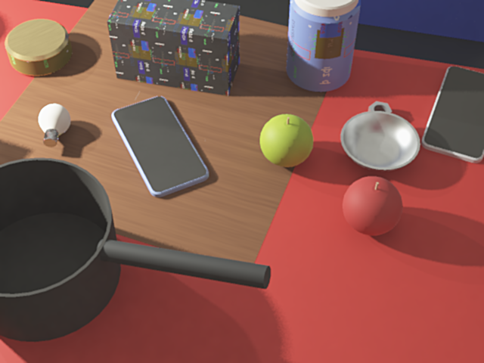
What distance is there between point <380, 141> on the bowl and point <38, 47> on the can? 465 millimetres
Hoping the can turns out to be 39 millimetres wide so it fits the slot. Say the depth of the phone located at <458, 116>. 964 millimetres
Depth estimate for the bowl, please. 943 millimetres
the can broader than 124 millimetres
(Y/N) N
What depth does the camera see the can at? 1006 millimetres
